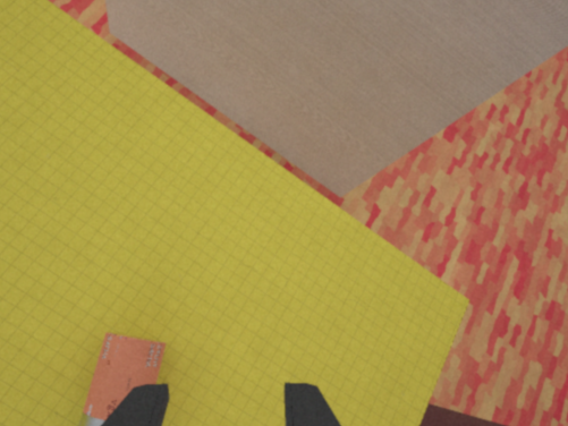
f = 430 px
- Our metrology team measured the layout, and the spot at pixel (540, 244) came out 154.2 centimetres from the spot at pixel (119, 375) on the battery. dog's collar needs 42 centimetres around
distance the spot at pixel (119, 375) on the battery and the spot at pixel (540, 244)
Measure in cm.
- That's given as 154.2 centimetres.
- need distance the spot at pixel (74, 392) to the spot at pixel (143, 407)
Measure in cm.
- I get 21.5 centimetres.
